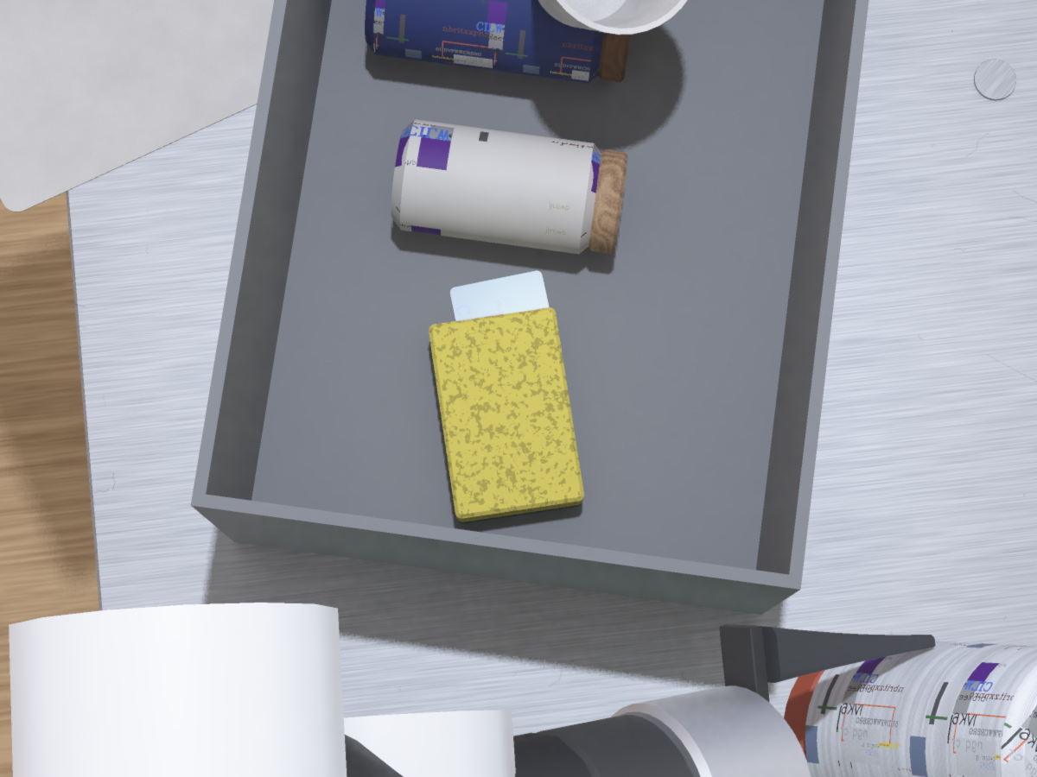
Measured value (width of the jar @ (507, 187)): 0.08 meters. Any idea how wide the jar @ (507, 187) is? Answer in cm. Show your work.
Real size ≈ 8.0 cm (as stated)
So the width is 8.0 cm.
